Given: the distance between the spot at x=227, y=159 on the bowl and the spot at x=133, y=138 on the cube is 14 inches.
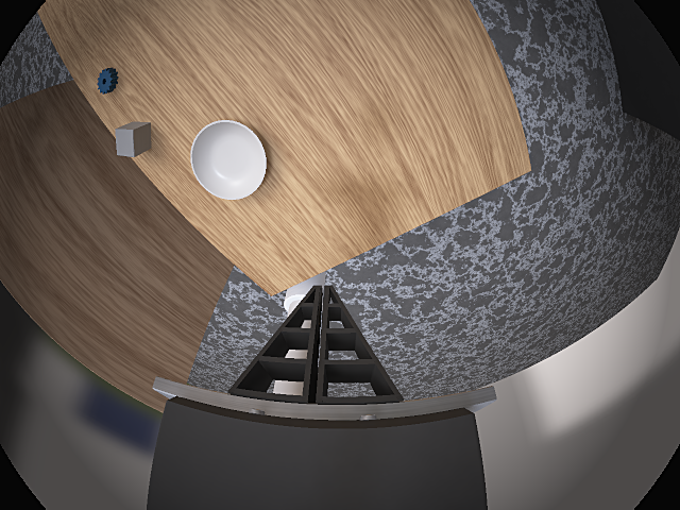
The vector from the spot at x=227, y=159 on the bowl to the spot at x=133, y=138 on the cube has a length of 14 inches.
